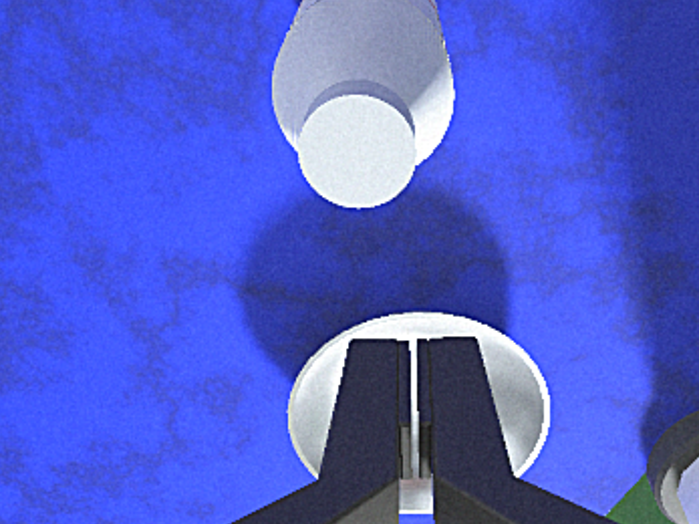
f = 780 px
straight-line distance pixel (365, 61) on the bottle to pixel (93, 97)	0.19 m
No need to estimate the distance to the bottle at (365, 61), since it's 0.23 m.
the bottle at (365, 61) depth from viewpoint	0.23 m
